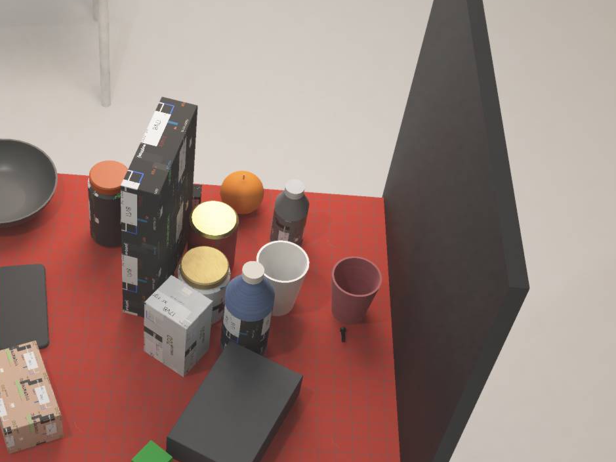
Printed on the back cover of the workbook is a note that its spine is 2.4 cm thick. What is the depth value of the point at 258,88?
roughly 328 cm
